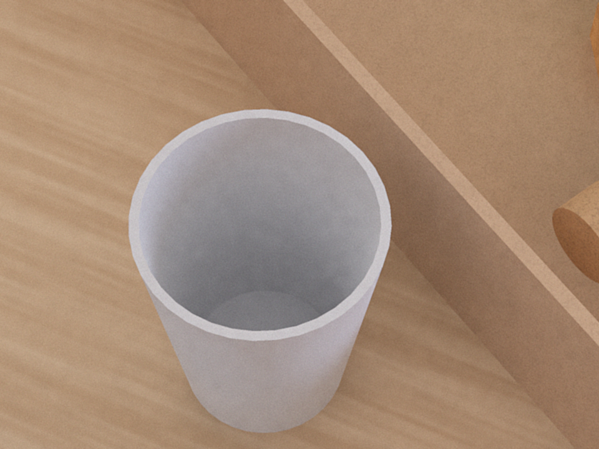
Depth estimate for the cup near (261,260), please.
623 mm
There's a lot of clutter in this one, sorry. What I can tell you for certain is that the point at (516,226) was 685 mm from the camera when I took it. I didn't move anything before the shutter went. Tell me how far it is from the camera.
685 mm
